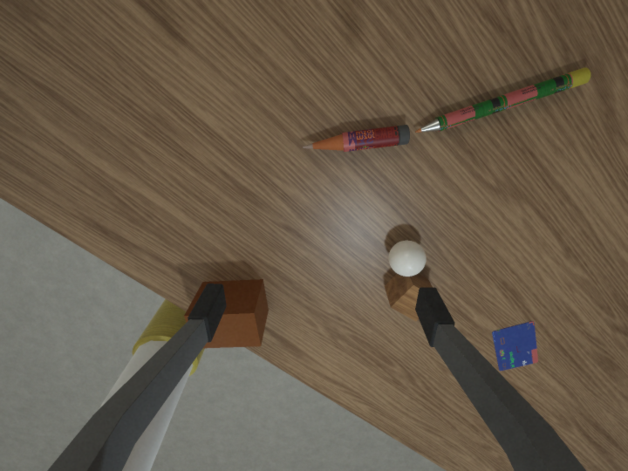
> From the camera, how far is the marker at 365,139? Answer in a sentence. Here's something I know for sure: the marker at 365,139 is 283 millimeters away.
The distance between the lens and the marker at 365,139 is 283 millimeters.
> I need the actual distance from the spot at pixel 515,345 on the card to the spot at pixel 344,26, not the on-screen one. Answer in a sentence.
Going straight from the spot at pixel 515,345 on the card to the spot at pixel 344,26 covers 451 millimeters.
